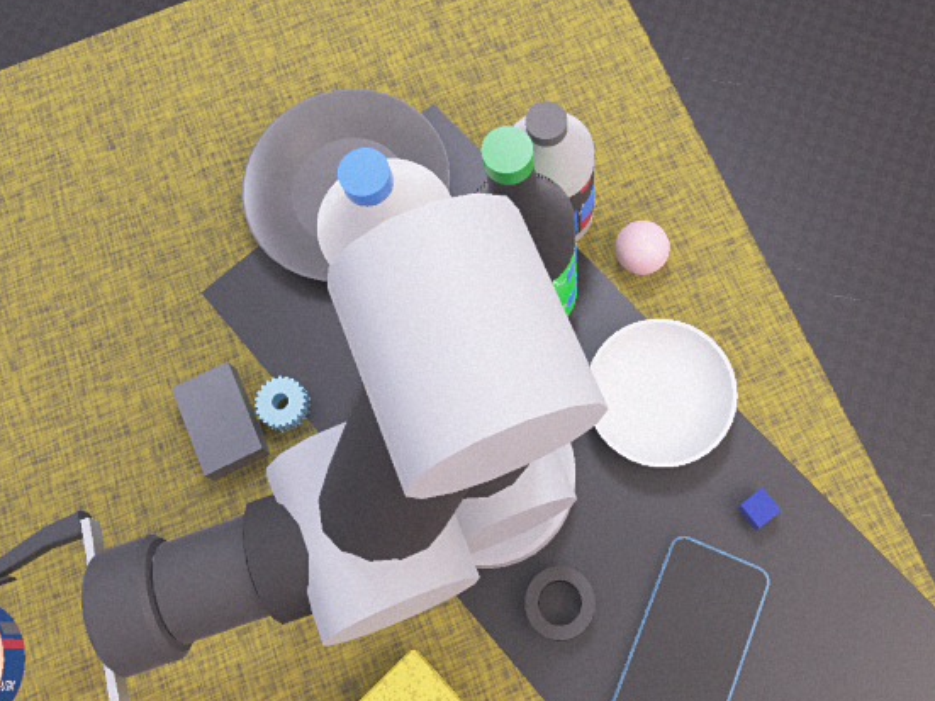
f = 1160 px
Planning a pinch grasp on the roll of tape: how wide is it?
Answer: My estimate is 2 inches.
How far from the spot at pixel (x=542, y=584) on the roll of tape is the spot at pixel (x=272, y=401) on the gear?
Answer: Looks like 10 inches.
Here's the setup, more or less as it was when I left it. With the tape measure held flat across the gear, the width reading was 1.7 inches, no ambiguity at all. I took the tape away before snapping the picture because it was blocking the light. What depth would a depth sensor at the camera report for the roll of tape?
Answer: That's 34 inches.
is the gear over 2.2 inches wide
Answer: No.
